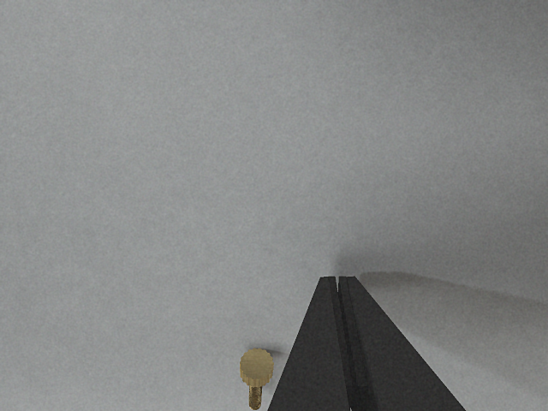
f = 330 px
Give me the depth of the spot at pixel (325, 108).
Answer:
0.076 metres
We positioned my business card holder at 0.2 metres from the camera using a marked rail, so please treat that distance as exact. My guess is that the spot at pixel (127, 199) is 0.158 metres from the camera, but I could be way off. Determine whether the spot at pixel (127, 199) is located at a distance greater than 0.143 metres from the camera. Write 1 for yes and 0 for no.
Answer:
0
